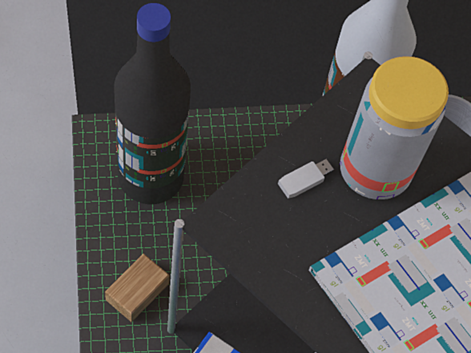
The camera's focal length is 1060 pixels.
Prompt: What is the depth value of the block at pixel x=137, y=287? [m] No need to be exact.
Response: 1.14

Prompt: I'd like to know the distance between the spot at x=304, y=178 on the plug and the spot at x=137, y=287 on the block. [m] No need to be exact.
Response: 0.29

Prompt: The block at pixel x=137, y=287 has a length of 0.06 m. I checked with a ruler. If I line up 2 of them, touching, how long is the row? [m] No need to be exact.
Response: 0.12

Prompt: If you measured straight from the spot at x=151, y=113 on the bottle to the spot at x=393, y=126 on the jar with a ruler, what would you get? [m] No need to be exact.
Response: 0.28

